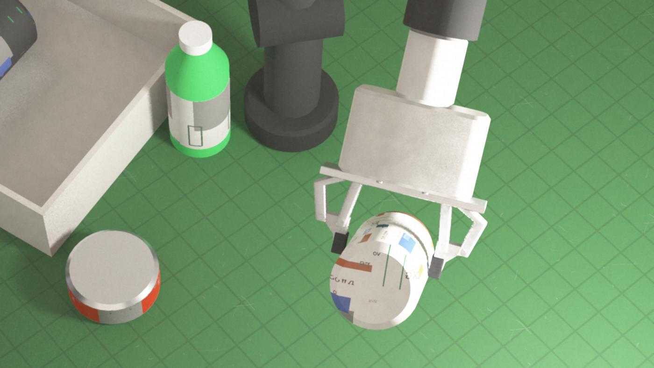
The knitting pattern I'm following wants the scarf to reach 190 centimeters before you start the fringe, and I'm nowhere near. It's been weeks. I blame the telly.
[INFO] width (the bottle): 5.9 centimeters
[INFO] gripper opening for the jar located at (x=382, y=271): 6.1 centimeters
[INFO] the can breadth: 8.4 centimeters
